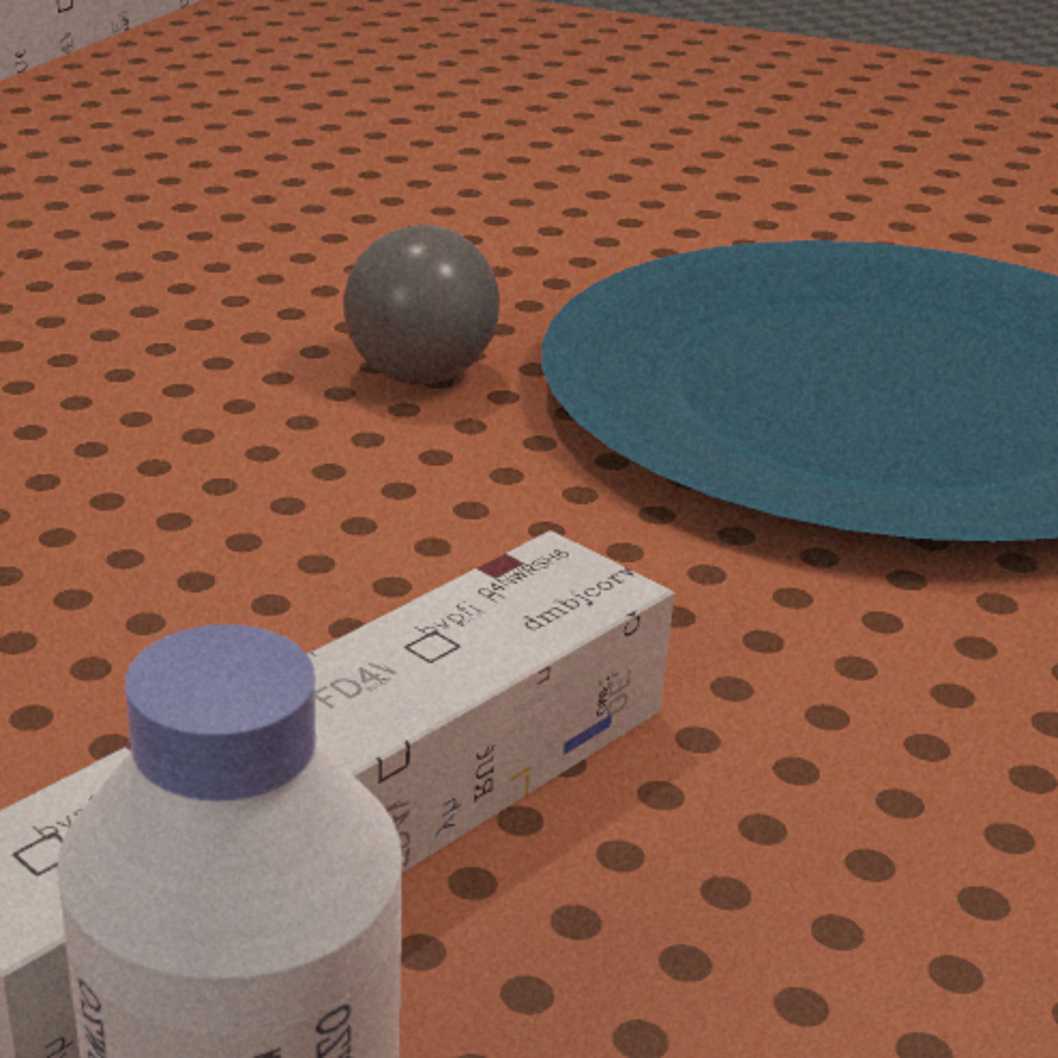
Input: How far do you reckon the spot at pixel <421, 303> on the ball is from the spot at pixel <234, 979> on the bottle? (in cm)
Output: 37.2
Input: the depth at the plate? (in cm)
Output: 61.6
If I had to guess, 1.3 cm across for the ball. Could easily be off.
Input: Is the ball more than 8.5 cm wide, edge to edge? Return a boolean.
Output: false
